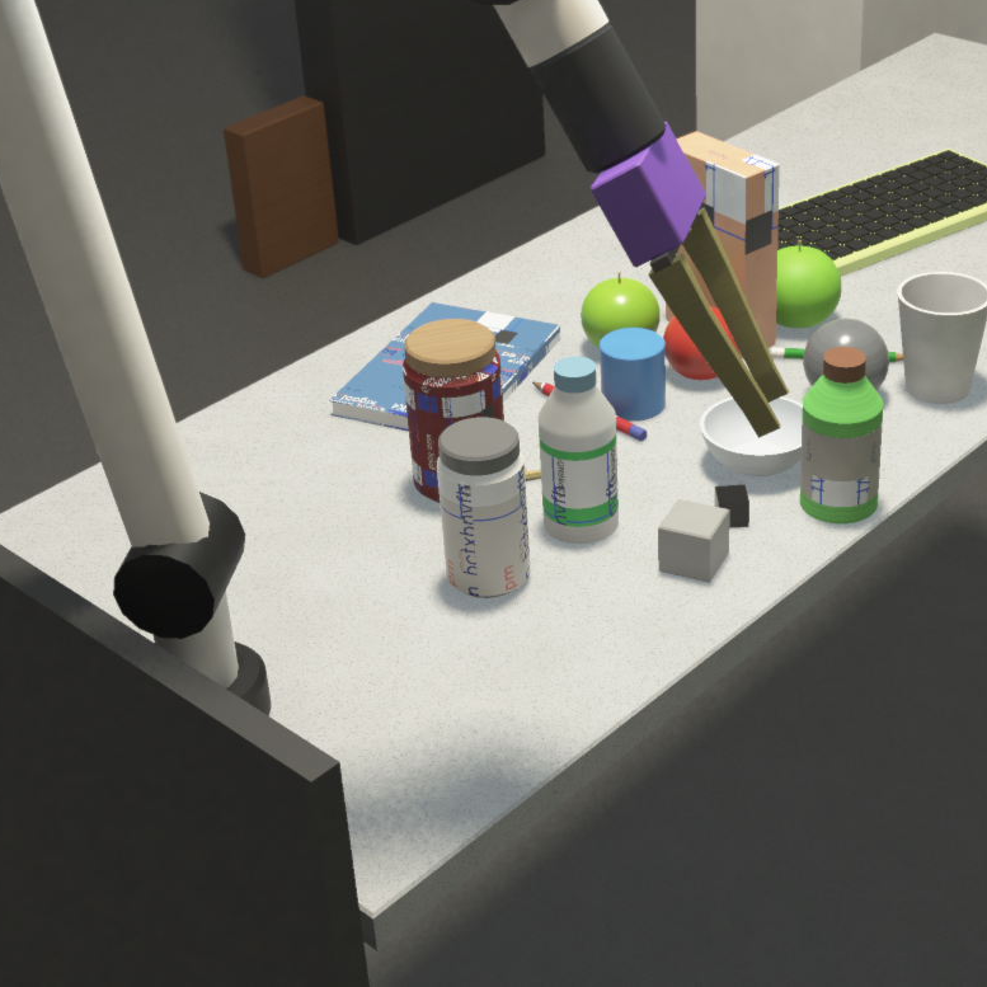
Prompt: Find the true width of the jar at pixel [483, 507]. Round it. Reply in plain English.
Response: Approximately 6 cm.

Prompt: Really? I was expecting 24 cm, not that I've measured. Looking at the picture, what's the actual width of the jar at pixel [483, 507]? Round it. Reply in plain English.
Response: Probably around 6 cm.

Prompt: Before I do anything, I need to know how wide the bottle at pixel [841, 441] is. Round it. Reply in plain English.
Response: 6 cm, roughly.

